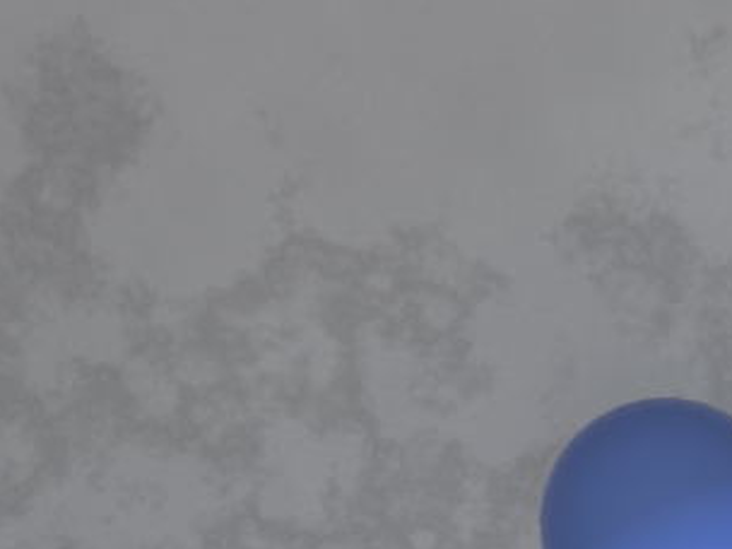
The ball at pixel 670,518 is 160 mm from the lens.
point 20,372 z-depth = 212 mm.
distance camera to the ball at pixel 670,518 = 160 mm.
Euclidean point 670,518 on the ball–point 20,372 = 123 mm.
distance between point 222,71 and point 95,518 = 91 mm.
